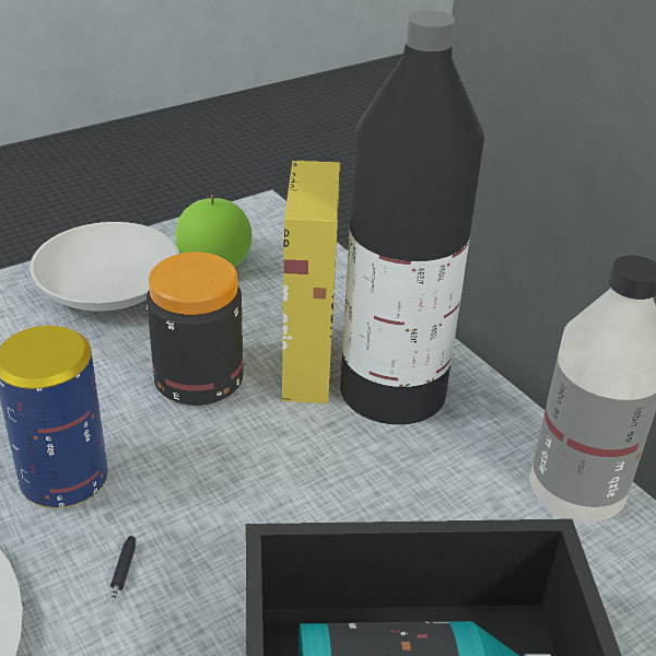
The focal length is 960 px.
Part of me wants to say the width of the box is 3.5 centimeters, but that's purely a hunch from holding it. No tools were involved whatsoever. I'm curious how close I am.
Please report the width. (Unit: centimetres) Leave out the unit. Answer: 3.7
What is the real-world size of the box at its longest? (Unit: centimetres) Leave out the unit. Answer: 19.3
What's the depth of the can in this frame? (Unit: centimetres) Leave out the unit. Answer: 63.9
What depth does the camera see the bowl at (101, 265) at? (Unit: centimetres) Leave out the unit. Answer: 94.5
